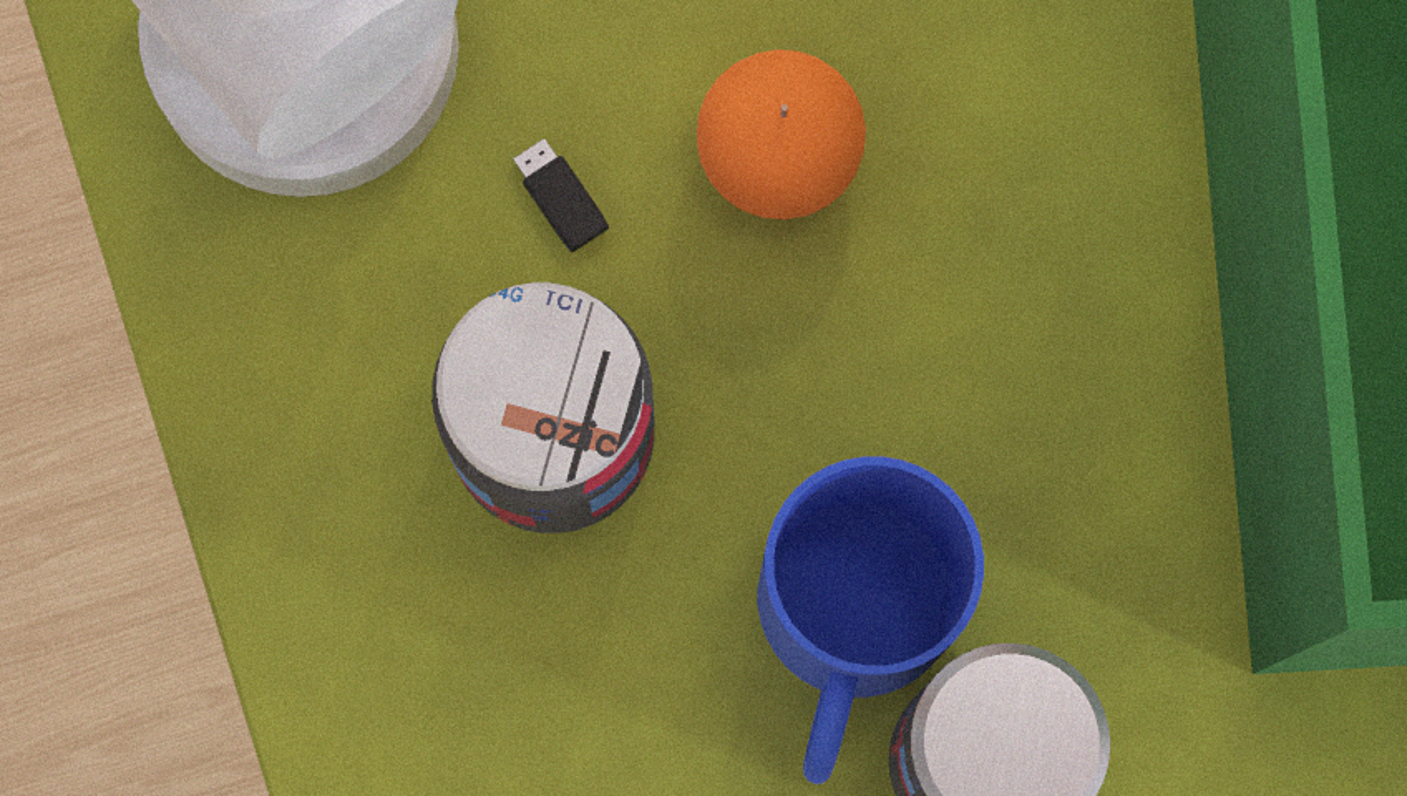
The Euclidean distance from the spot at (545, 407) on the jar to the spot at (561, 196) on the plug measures 14 cm.
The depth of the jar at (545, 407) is 107 cm.
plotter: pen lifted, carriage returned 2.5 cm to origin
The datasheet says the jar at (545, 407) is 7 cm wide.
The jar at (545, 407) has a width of 7 cm.
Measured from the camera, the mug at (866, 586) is 107 cm away.
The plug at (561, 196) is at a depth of 109 cm.
